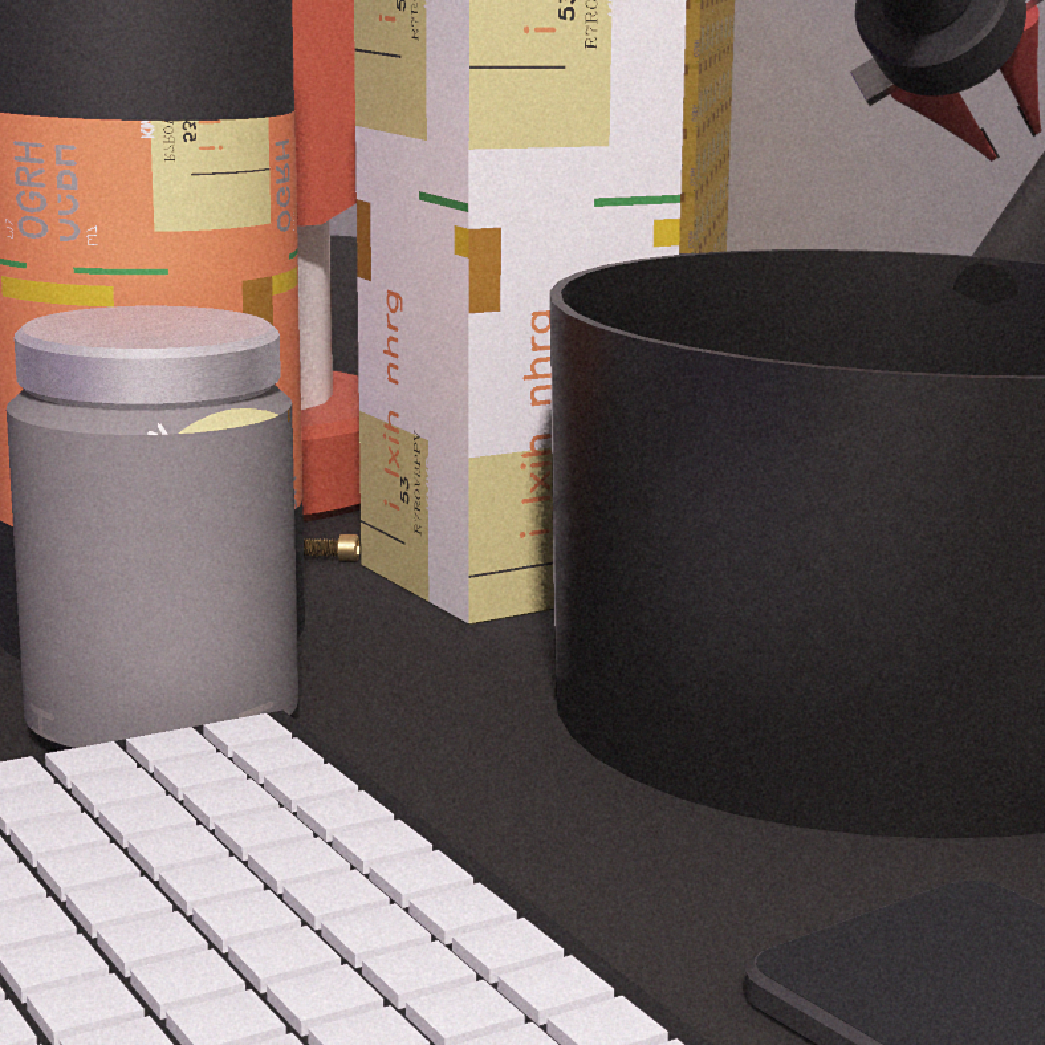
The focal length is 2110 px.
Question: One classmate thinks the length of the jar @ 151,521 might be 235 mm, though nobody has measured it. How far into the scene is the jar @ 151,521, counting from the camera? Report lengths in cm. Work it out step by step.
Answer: Physical size: about 10.9 cm
Edges: (143, 306), (168, 730)
Size in the image = sqrt((168 - 143)^2 + (730 - 306)^2) = 425 px
Depth = focal length * physical size / size in the image = 2110 * 10.9 / 425 = 54.1 cm
